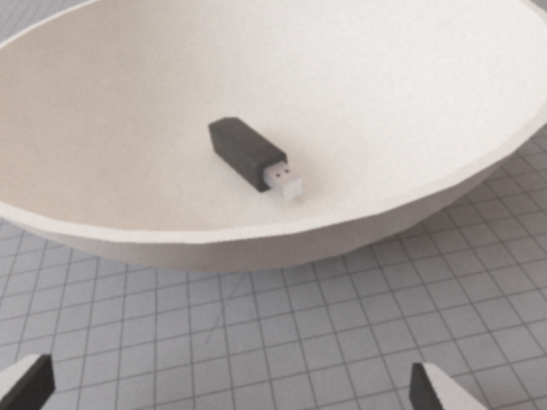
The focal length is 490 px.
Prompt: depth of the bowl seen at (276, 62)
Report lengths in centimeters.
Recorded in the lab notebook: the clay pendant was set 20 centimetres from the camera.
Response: ~22.8 centimetres.

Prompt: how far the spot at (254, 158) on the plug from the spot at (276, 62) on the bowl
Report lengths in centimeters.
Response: ~8.1 centimetres.

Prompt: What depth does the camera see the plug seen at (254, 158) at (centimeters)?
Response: ~16.5 centimetres.

